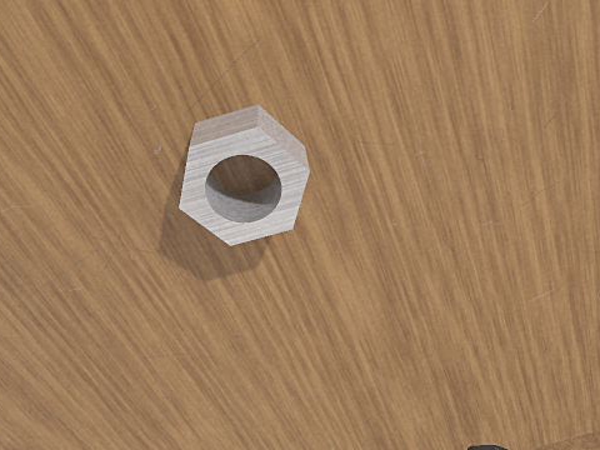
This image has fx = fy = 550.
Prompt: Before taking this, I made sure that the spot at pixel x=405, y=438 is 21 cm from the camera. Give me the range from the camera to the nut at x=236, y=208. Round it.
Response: About 14 cm

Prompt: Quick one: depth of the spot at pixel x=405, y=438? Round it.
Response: 21 cm

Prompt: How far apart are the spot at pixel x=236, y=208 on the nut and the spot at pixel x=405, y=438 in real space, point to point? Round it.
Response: About 12 cm

